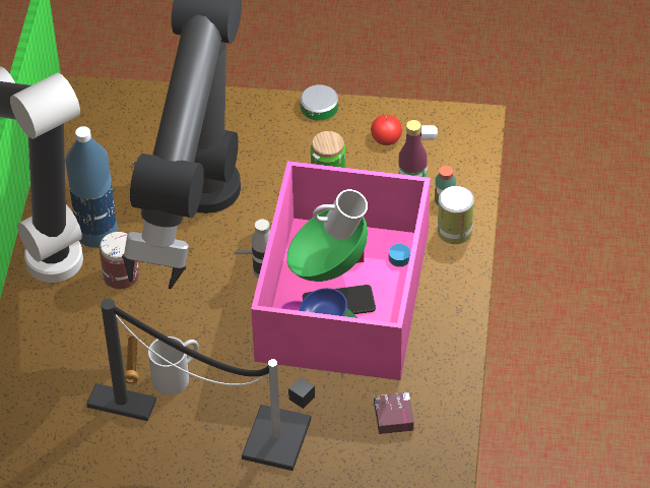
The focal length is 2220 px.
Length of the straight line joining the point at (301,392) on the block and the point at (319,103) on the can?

About 2.6 feet.

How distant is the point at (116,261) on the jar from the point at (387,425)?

About 2.2 feet.

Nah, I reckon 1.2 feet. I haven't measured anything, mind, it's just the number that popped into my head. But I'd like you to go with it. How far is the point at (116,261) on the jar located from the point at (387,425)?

About 2.2 feet.

